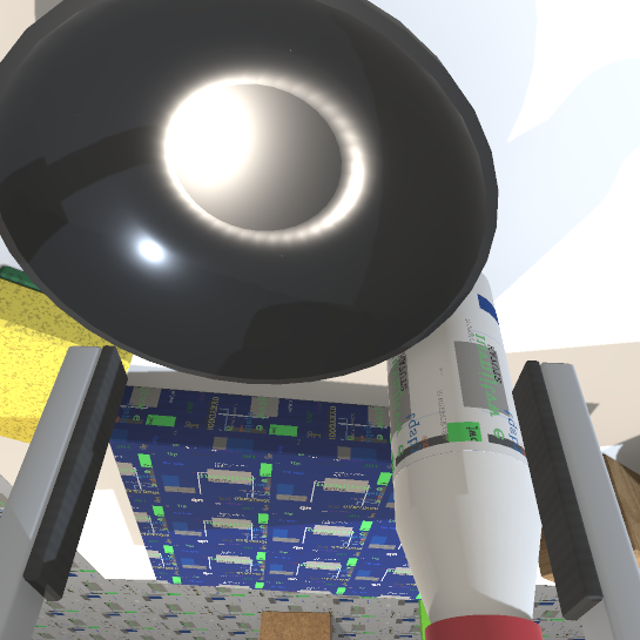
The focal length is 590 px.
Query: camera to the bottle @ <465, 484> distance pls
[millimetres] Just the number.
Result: 161
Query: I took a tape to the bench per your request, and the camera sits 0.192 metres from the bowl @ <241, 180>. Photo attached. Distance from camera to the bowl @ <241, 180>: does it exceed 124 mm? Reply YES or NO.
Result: YES
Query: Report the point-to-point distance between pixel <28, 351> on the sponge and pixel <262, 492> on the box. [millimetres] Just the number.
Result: 136
